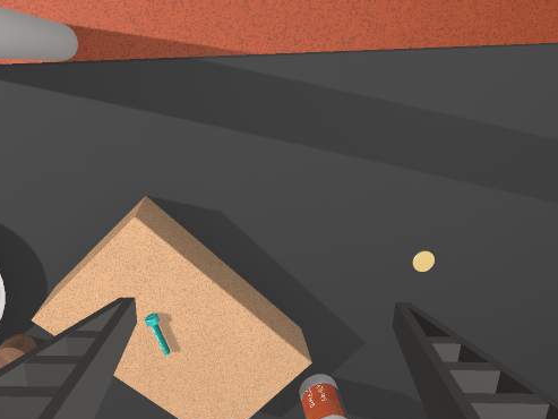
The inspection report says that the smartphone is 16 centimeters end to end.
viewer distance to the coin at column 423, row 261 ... 46 centimeters
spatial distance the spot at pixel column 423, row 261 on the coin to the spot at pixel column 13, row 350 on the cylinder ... 42 centimeters
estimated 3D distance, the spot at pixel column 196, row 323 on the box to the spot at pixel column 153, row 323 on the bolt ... 4 centimeters
